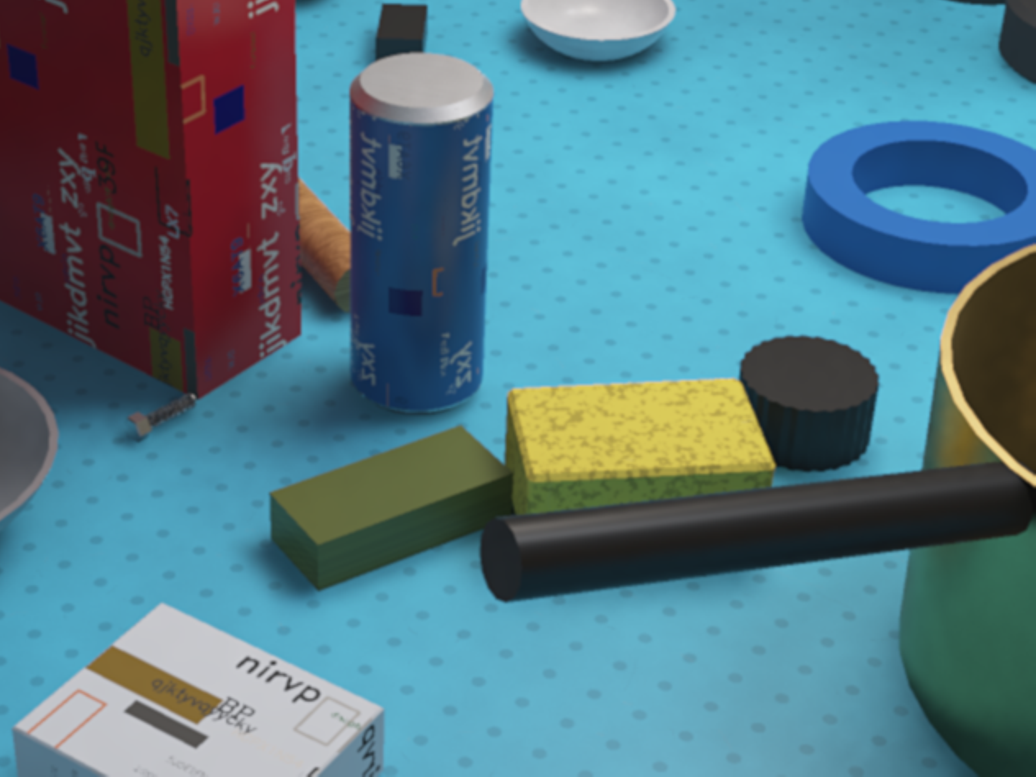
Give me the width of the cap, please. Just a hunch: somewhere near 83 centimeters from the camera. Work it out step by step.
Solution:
Distance from the camera ≈ 79.8 cm
Edges: (746, 395), (874, 411)
Size in the image = √((874 − 746)² + (411 − 395)²) = 129 px
Focal length ≈ 2130 px
Physical size = distance from the camera × size in the image ÷ focal length = 79.8 × 129 ÷ 2130 = 4.8 cm
